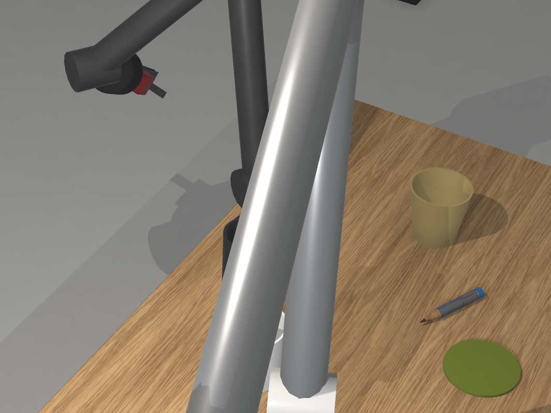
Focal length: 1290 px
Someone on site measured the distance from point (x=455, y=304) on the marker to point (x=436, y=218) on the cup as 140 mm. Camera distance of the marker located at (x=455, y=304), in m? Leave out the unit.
1.815
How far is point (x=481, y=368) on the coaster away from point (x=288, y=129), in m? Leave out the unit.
0.735
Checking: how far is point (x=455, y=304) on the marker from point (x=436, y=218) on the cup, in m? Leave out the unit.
0.14
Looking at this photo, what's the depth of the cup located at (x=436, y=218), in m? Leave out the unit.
1.882
